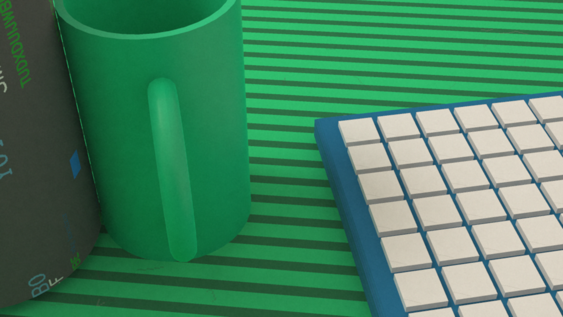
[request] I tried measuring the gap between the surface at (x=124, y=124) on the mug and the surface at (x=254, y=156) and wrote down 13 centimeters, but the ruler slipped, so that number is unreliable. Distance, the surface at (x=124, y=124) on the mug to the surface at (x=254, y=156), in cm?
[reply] 10.6 centimeters.
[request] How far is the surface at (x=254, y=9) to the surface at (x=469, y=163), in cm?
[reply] 19.2 centimeters.
